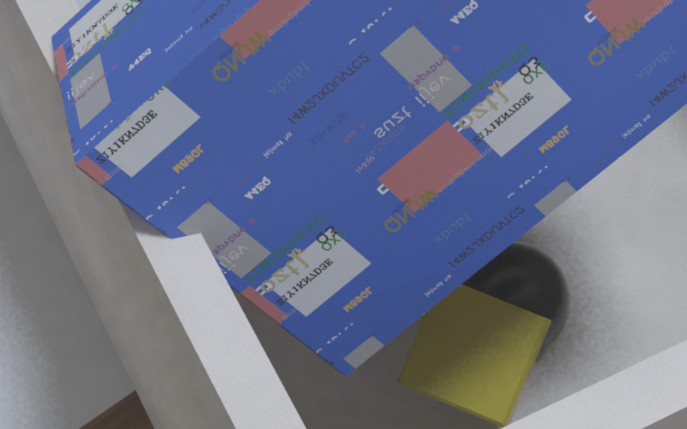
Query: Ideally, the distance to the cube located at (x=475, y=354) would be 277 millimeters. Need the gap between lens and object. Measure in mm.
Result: I'd say 487 millimeters.
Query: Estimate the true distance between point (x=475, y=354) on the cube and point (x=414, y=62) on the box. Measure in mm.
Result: Approximately 142 millimeters.
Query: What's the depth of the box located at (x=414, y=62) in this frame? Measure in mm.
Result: Its depth is about 369 millimeters.
